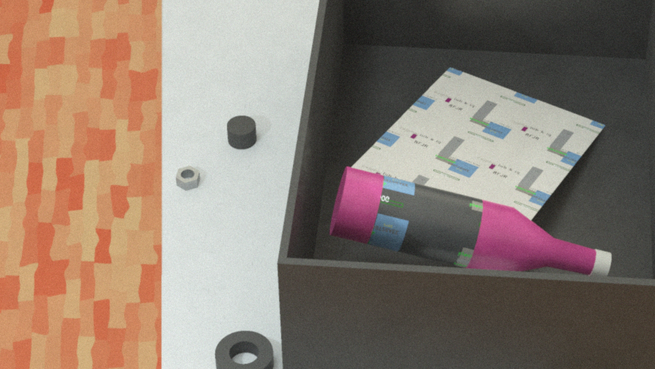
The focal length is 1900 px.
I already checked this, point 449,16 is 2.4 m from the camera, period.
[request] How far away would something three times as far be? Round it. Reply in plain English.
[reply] It works out to 7.2 m.
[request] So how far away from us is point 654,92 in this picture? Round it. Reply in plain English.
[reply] The depth is 2.3 m.
